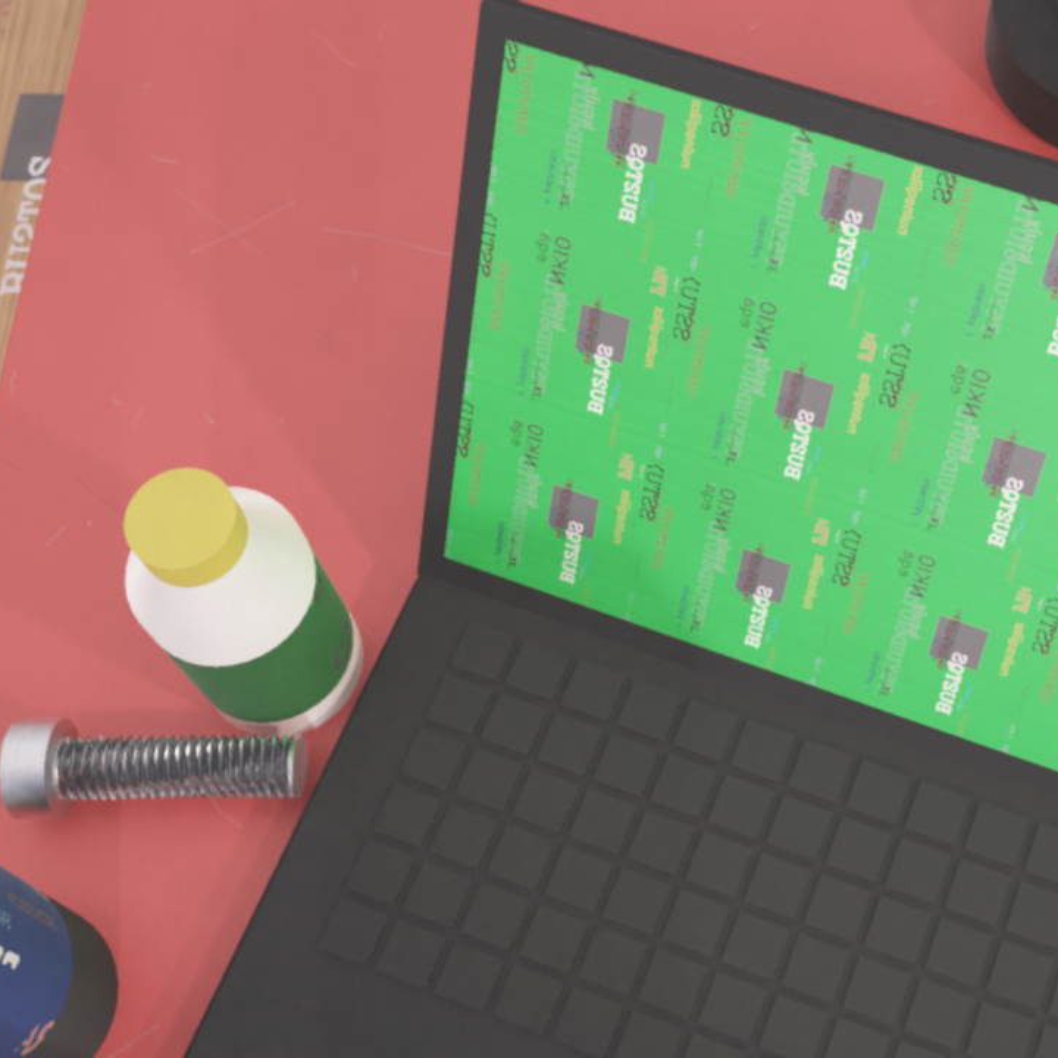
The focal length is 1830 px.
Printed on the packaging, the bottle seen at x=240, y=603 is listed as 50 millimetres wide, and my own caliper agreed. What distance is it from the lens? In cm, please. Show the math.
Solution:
Actual span = 5.0 cm (from the question)
Edges: (171, 657), (307, 540)
Apparent span = √((307 − 171)² + (657 − 540)²) = 179 px
Depth = focal length × actual span / apparent span = 1830 × 5.0 / 179 = 51.1 cm
